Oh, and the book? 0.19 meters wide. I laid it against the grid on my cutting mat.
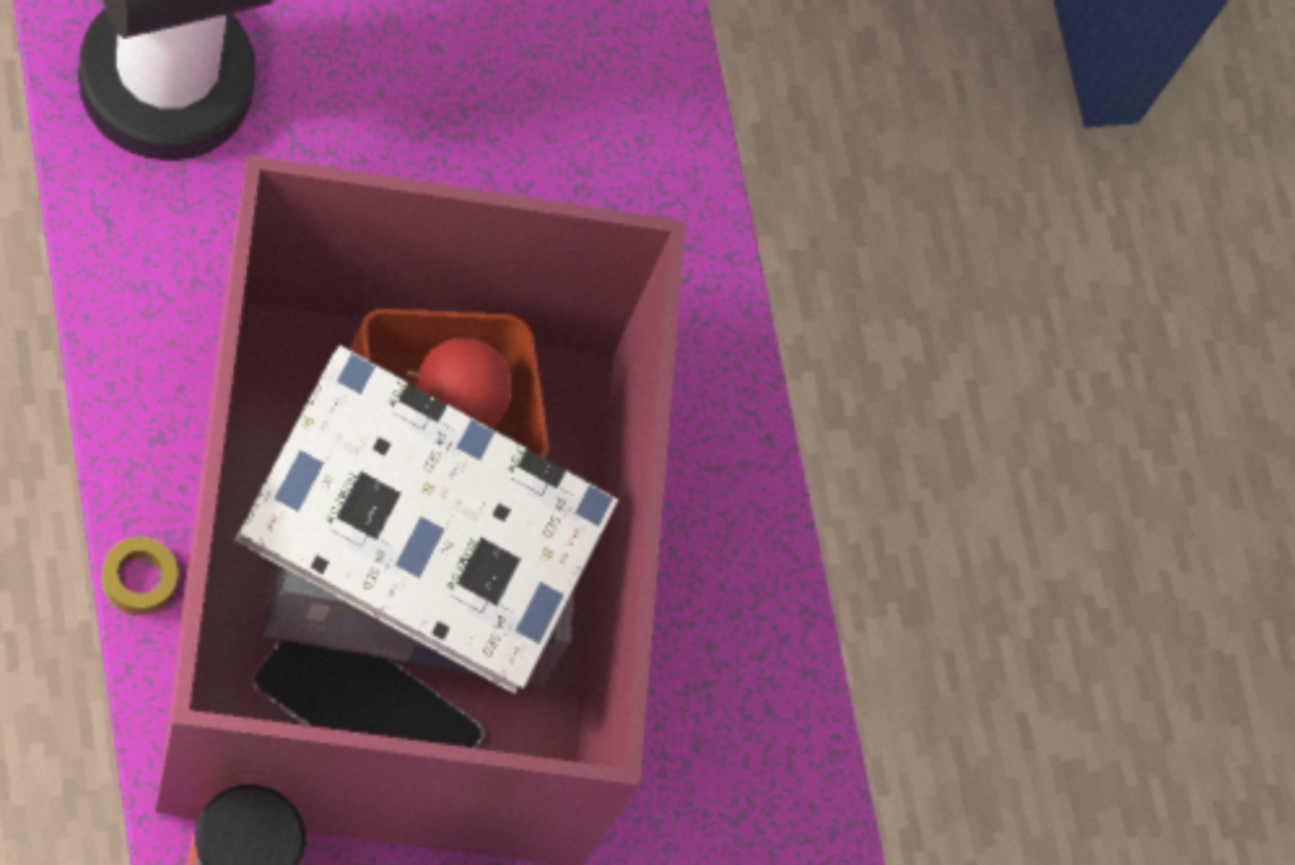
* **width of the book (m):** 0.19
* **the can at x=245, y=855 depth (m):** 2.69
